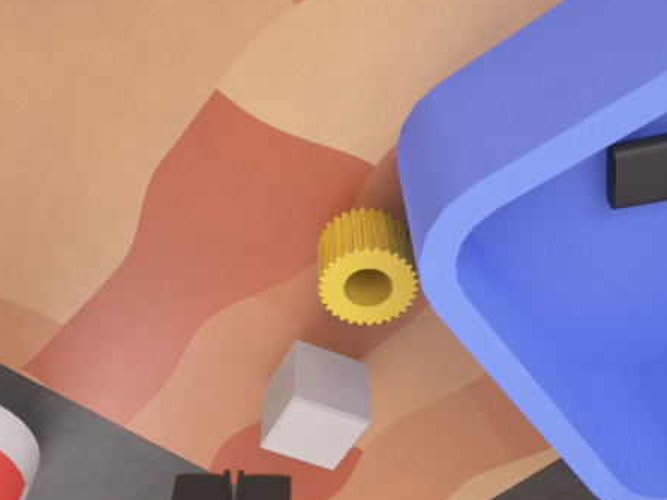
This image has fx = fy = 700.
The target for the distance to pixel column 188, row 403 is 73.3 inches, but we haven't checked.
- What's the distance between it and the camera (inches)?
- 9.8 inches or so.
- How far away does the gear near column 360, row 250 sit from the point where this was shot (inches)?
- Close to 7.3 inches.
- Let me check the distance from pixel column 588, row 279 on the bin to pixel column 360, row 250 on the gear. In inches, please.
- Just about 2.9 inches.
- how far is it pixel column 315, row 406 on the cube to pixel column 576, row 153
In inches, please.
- Approximately 4.5 inches.
